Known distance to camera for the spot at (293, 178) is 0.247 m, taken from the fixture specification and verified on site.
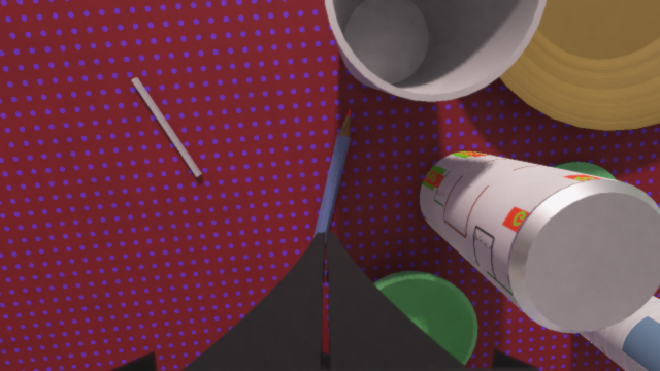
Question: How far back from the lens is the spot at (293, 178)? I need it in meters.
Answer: 0.247 m

